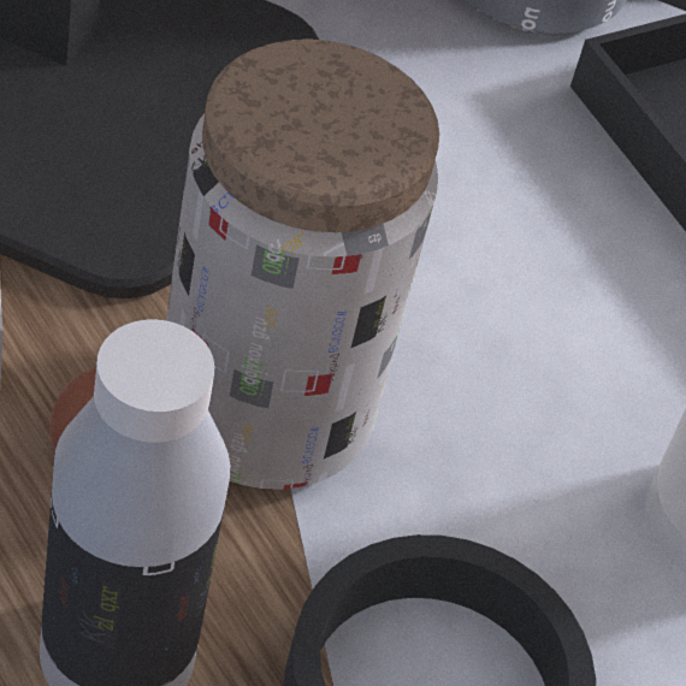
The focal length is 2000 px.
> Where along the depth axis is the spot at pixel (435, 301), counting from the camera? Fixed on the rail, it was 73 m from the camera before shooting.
73 m can't be right. It looks like about 73 centimeters.
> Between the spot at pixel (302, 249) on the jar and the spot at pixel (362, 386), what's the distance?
~7.7 centimeters
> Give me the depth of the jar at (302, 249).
~57 centimeters
